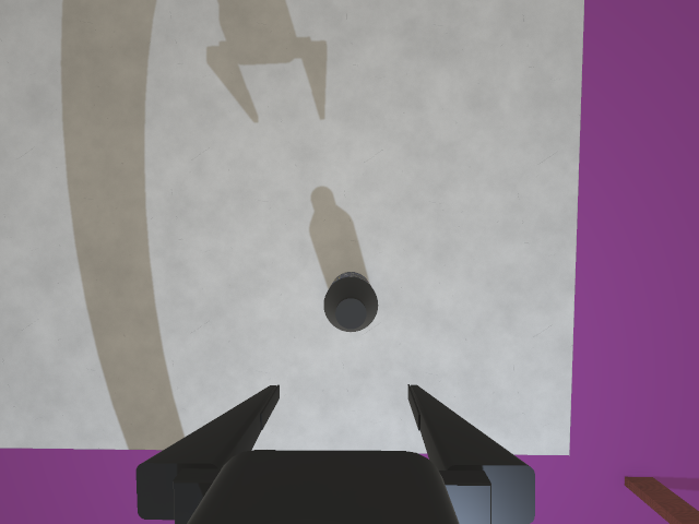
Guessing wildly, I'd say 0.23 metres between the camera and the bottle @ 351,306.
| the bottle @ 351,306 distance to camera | 0.291 metres. |
